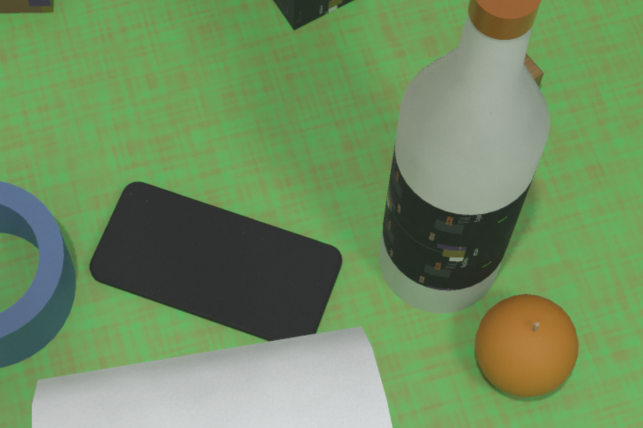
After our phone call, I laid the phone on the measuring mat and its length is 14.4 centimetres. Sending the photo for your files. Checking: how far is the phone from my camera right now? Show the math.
True span ≈ 14.4 cm (from the question)
Edges: (107, 226), (327, 302)
Span in pixels = √((327 - 107)² + (302 - 226)²) = 233 px
Focal length ≈ 1340 px
Distance = focal length × true span / span in pixels = 1340 × 14.4 / 233 = 82.8 cm
